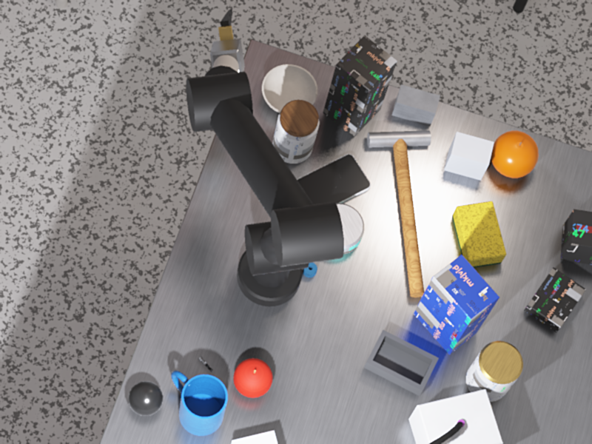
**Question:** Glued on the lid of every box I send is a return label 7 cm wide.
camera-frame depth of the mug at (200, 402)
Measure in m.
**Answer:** about 2.74m

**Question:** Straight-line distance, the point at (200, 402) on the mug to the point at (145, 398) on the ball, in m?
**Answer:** about 0.11m

